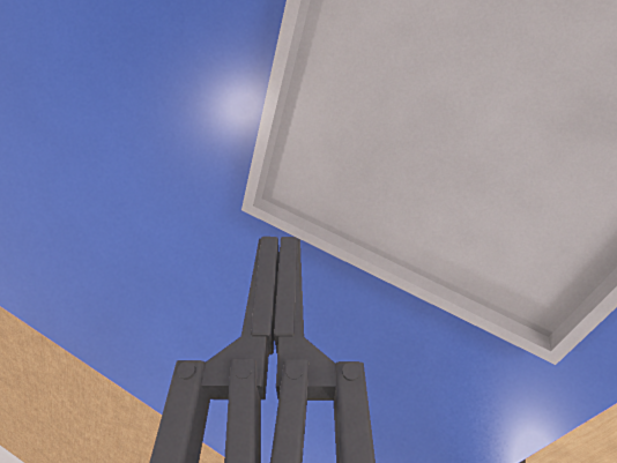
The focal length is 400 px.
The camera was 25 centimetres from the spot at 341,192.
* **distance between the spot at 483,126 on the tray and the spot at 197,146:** 18 centimetres
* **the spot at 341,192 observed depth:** 25 centimetres
